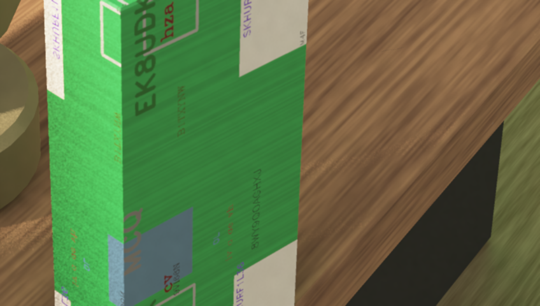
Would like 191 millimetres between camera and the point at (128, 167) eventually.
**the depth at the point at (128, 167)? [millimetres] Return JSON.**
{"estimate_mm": 680}

